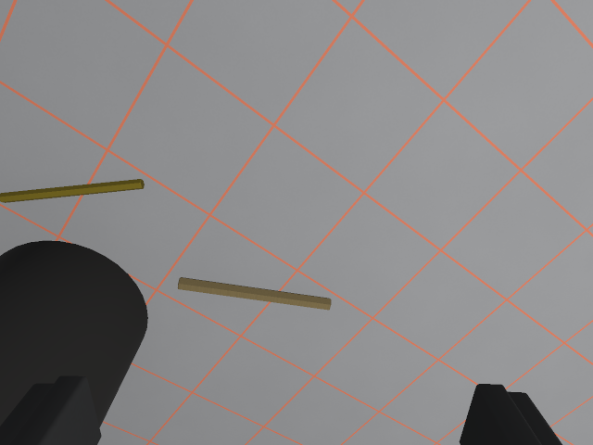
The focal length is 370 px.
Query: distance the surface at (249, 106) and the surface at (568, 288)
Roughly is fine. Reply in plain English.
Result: About 7 in apart.
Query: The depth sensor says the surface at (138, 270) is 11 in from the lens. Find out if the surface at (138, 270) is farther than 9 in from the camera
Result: Yes.
